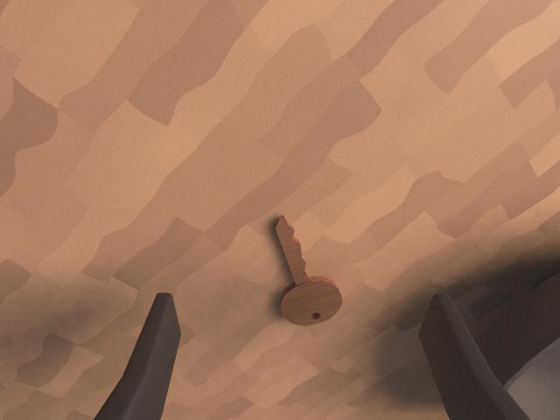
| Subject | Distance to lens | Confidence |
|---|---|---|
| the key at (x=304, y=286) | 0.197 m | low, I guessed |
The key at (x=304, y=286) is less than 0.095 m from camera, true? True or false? false
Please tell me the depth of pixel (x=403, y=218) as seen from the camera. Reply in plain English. The range from the camera to pixel (x=403, y=218) is 0.137 m.
